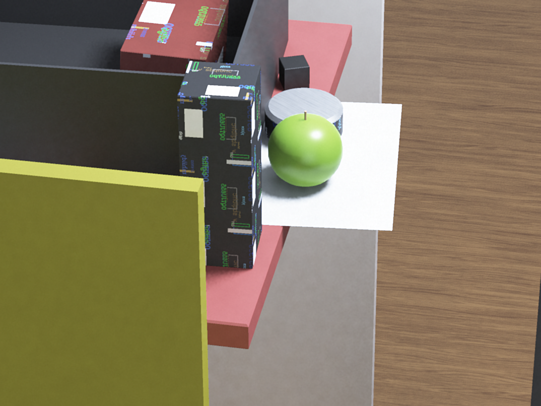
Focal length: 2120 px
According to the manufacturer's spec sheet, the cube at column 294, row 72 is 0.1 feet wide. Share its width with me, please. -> 0.1 feet
